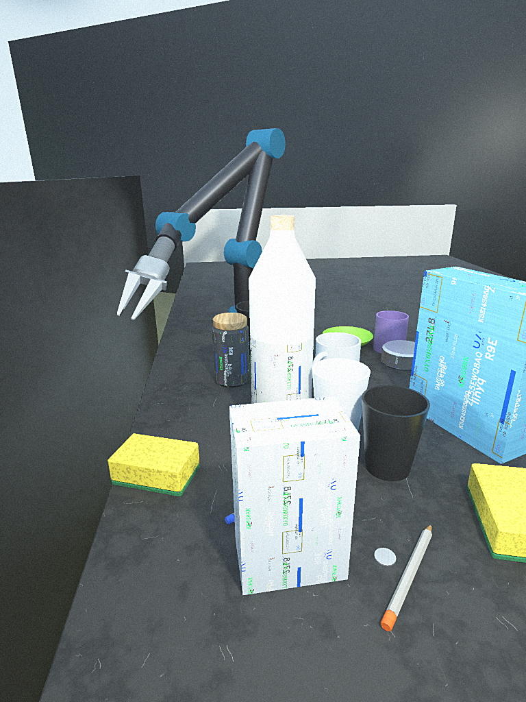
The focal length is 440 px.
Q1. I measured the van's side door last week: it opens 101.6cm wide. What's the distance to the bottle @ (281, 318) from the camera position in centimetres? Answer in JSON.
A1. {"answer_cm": 55.2}

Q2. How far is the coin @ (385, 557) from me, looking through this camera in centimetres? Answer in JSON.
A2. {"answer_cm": 44}

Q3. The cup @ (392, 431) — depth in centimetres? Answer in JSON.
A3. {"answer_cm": 51.2}

